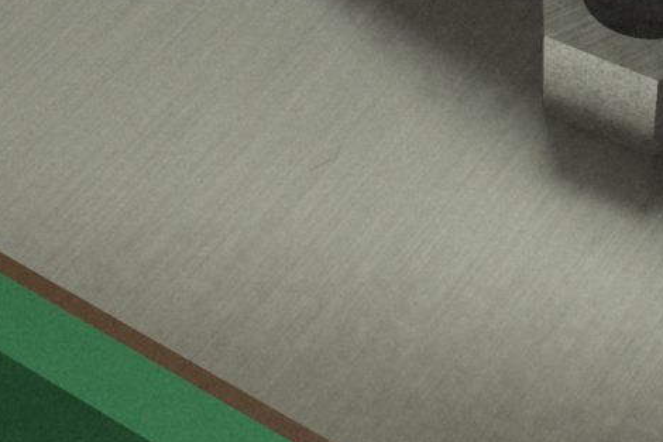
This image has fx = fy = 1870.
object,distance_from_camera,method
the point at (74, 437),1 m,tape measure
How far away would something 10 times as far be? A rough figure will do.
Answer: 10 m
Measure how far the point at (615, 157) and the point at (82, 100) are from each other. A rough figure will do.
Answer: about 0.08 m
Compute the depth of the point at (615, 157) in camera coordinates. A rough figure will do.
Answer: about 0.27 m
